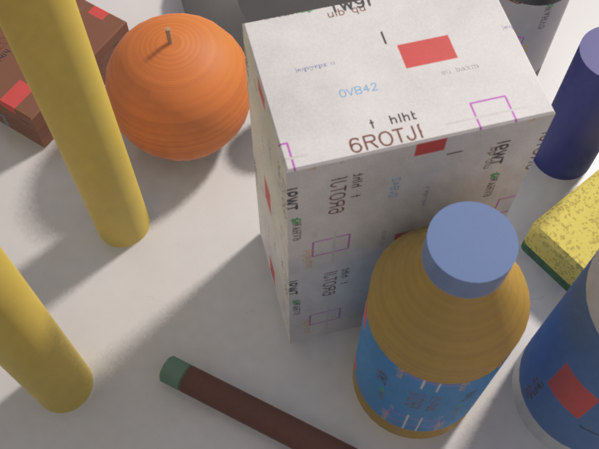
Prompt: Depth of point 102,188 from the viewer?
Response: 37.5 centimeters

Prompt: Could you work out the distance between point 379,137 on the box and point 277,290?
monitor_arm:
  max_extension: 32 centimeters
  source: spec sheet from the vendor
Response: 16 centimeters

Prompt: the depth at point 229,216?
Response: 43.8 centimeters

